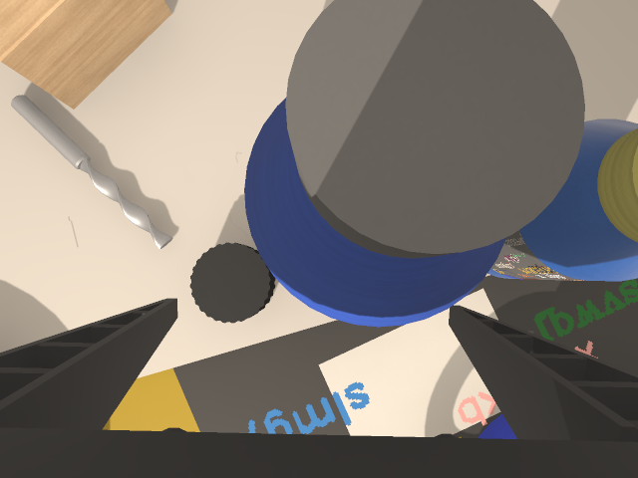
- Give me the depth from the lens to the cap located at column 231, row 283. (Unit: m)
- approximately 0.185 meters
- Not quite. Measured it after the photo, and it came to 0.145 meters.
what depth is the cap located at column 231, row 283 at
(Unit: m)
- 0.145 meters
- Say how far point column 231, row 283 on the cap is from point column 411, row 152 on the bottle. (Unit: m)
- approximately 0.116 meters
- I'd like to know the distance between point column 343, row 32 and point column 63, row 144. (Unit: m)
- approximately 0.152 meters
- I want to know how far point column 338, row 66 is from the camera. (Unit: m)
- approximately 0.037 meters
